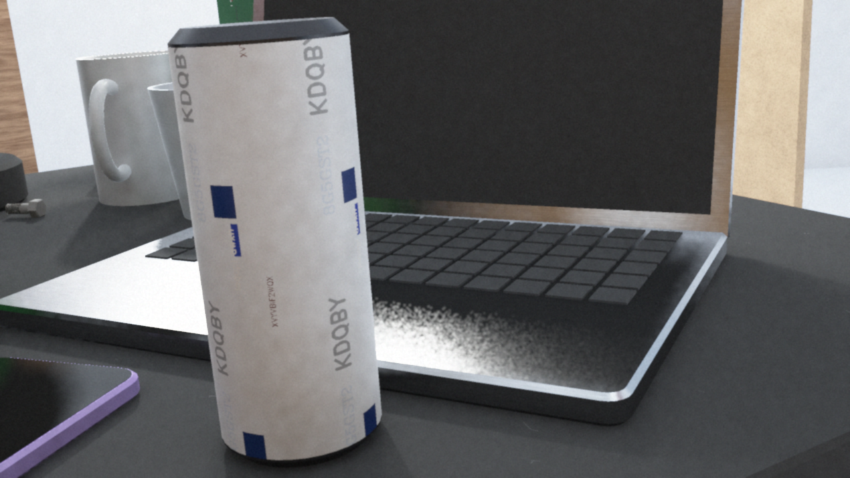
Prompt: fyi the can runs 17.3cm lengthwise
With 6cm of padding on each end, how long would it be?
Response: That comes to 29.3cm.

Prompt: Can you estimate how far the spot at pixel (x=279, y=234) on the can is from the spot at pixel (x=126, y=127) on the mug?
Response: The Euclidean distance from the spot at pixel (x=126, y=127) on the mug to the spot at pixel (x=279, y=234) on the can measures 58.3cm.

